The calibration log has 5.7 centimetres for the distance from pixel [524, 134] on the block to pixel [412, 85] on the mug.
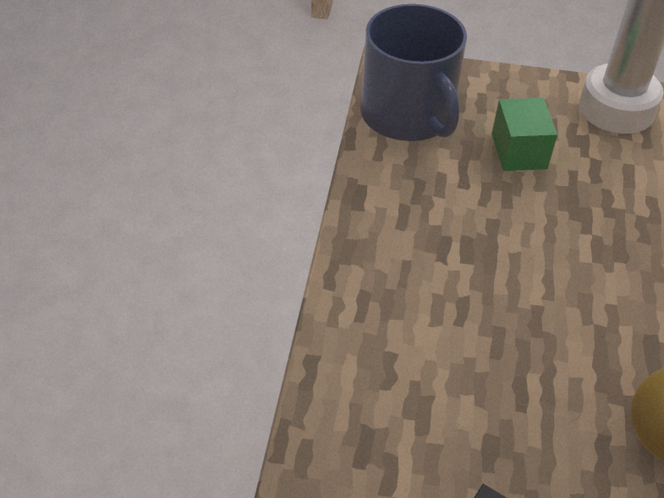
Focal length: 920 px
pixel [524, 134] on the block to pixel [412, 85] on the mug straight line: 5.7 centimetres
